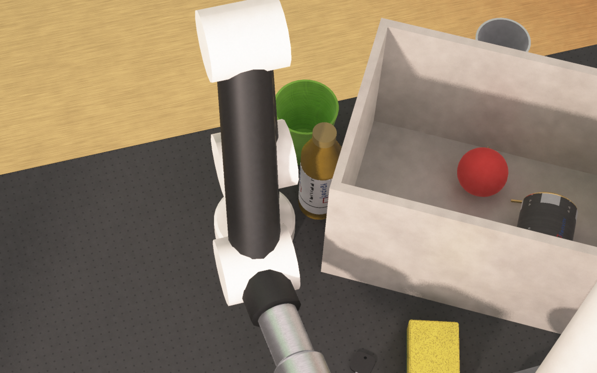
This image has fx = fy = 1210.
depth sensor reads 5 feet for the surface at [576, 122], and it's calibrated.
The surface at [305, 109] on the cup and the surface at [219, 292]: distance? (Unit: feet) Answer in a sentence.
In the real scene, the surface at [305, 109] on the cup and the surface at [219, 292] are separated by 1 foot, point to point.
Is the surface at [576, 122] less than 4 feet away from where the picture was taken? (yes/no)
no
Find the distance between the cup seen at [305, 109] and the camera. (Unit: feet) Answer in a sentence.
The z-distance from the camera to the cup seen at [305, 109] is 5 feet.
